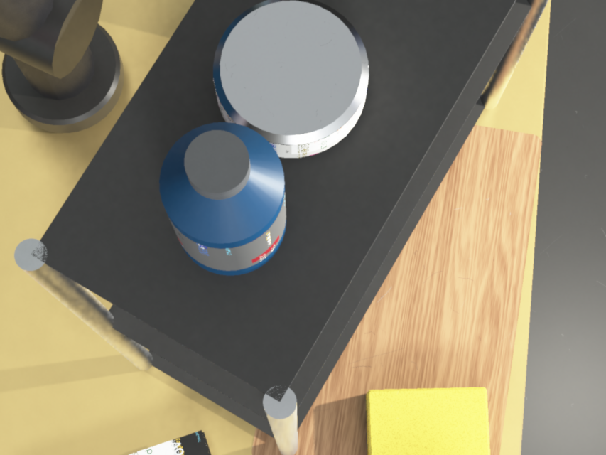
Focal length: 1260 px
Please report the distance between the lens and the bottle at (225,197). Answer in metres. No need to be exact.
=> 0.59 m
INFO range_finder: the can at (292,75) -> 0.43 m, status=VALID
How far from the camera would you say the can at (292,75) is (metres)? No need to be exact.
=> 0.43 m
